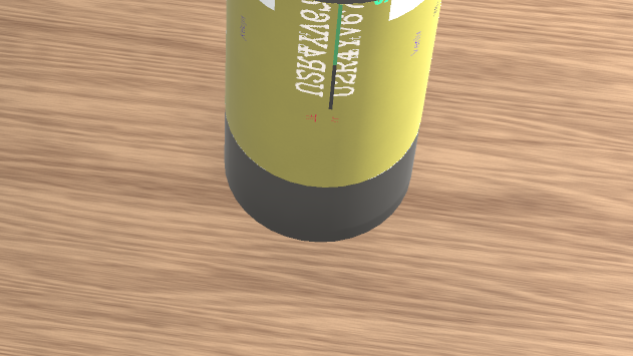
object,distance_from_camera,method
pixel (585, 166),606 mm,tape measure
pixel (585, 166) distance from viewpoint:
606 mm.
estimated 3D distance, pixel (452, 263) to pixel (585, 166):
58 mm.
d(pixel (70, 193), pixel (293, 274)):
77 mm.
